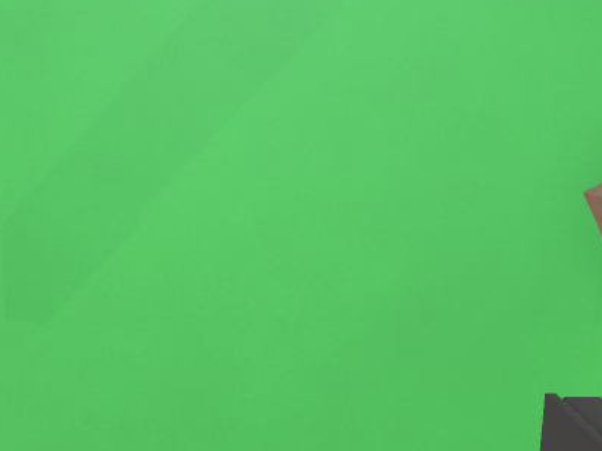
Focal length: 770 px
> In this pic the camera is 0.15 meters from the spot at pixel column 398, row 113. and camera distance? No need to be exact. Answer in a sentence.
The depth is 0.15 meters.
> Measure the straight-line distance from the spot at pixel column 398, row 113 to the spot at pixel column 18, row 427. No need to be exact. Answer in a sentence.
It comes to 0.1 meters.
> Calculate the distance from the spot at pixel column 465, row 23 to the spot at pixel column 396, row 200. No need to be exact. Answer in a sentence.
I get 0.04 meters.
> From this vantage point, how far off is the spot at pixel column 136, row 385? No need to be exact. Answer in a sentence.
The depth is 0.15 meters.
